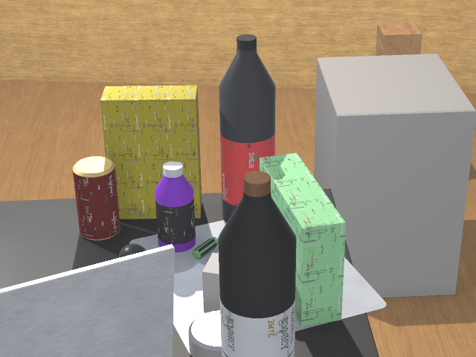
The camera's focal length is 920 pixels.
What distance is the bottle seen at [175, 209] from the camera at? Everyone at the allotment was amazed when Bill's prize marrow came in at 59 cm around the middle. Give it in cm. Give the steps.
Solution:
Real size ≈ 14.5 cm
Endpoints: (172, 161), (177, 252)
Size in the image = √((177 - 172)² + (252 - 161)²) = 91 px
Distance = focal length · real size / size in the image = 920 · 14.5 / 91 = 146.6 cm
